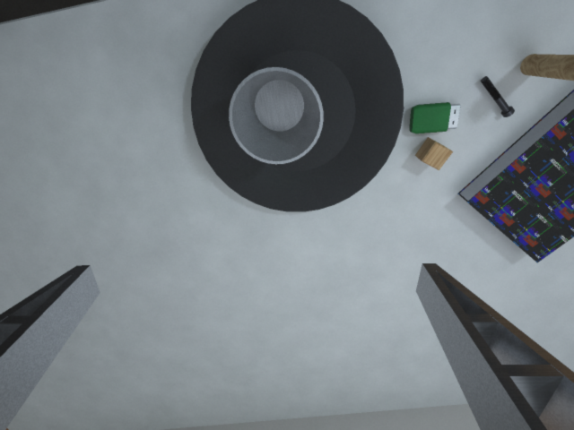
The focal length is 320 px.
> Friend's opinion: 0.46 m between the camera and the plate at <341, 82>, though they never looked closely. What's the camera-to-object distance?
0.365 m.
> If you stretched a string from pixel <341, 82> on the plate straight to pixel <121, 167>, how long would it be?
0.294 m.
